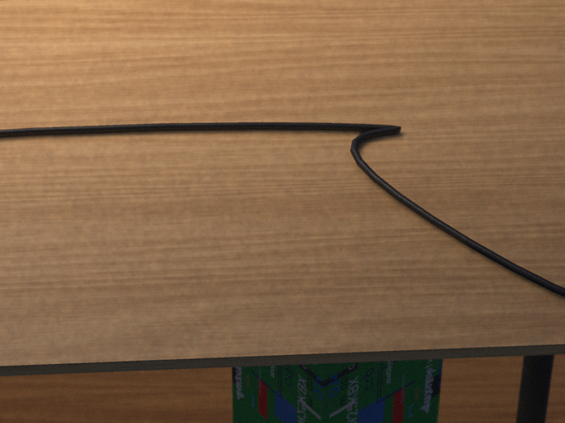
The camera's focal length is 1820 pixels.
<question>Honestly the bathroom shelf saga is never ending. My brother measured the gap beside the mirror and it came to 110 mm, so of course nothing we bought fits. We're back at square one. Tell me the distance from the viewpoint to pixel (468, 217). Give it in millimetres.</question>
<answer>Estimated at 711 mm.</answer>
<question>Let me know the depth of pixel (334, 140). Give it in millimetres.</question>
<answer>I'd estimate 750 mm.</answer>
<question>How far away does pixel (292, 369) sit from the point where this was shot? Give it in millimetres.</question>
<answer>Somewhere near 837 mm.</answer>
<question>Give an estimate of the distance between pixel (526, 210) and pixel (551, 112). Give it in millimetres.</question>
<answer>Looks like 68 mm.</answer>
